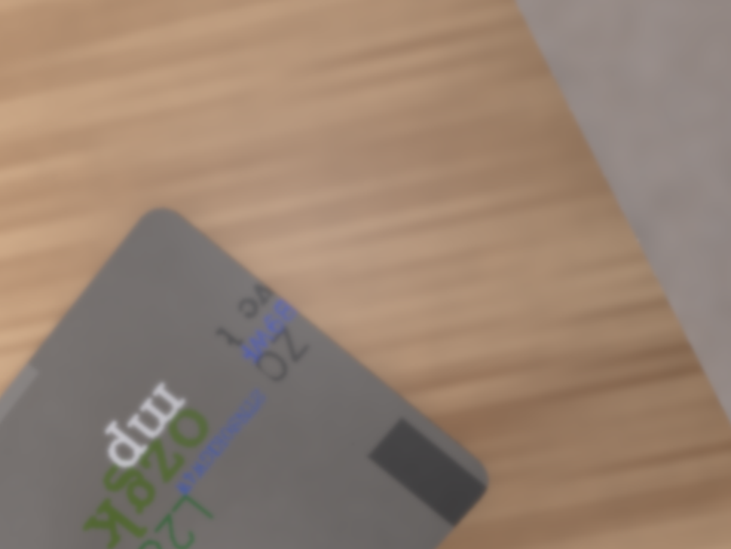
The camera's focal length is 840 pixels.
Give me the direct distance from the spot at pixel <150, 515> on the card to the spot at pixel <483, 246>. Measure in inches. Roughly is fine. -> 2 in
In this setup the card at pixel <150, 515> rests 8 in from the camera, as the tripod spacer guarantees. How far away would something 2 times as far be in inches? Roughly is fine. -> 16 in
